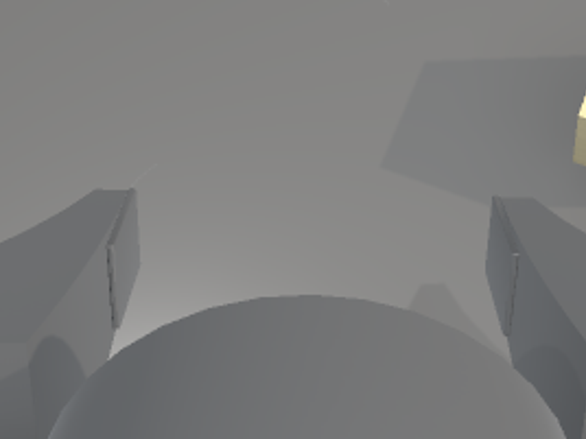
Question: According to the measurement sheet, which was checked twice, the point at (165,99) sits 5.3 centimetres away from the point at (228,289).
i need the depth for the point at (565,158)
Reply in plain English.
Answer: The distance from the camera to the point at (565,158) is 21.9 centimetres.

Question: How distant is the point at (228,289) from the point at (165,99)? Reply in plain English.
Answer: The 3D distance between the point at (165,99) and the point at (228,289) comes to 5.3 centimetres.

